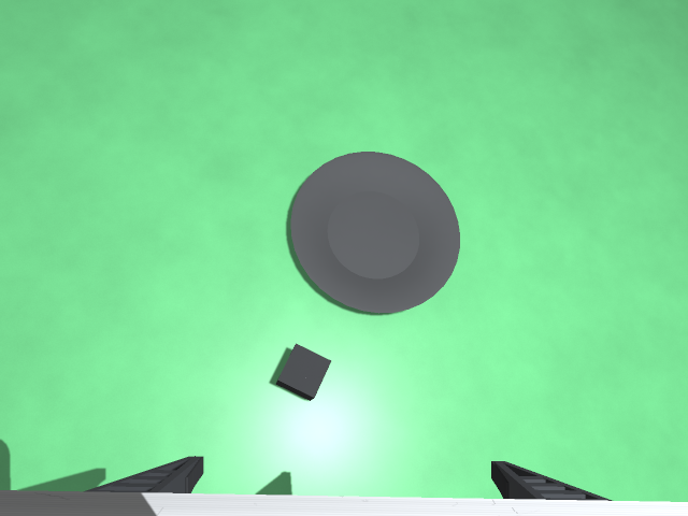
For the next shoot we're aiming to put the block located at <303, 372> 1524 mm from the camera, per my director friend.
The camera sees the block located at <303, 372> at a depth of 370 mm.
